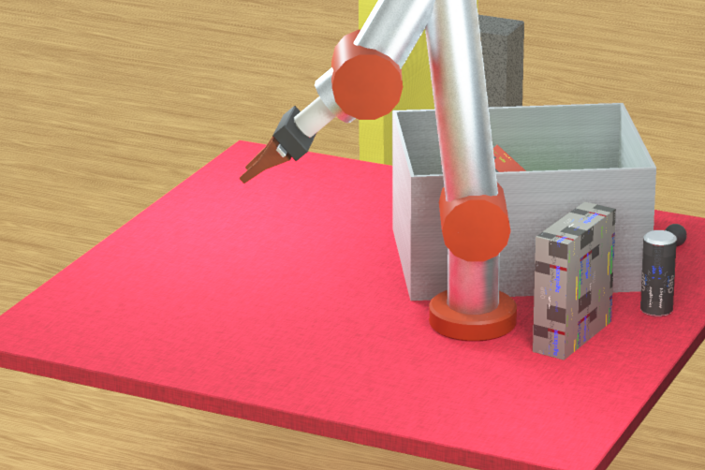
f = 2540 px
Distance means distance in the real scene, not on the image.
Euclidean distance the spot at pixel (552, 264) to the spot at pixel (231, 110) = 3.11 m.
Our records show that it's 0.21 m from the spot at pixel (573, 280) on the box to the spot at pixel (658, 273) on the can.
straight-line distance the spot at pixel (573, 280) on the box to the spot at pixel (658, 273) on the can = 0.21 m.
